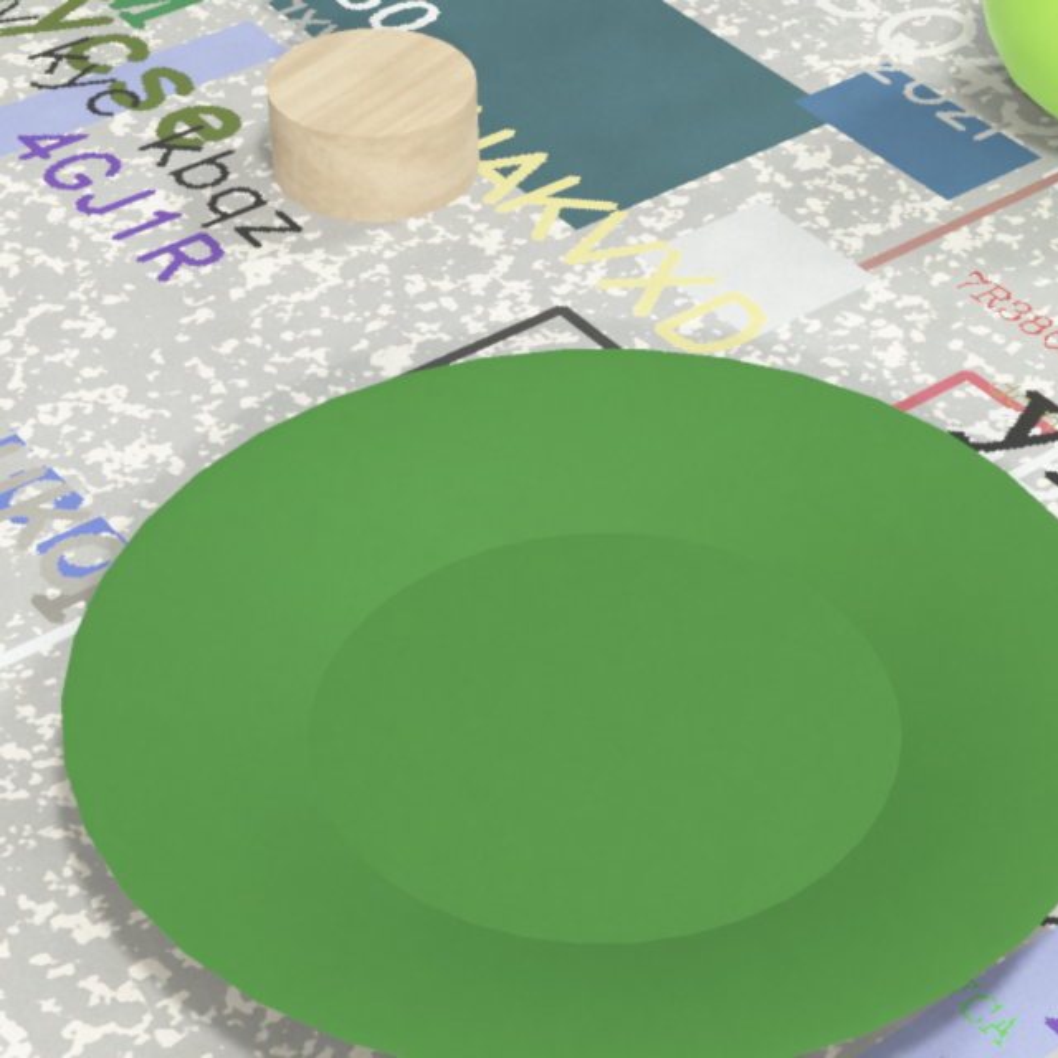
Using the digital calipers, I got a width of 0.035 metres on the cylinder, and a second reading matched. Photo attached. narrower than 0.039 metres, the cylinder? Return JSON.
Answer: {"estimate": true}
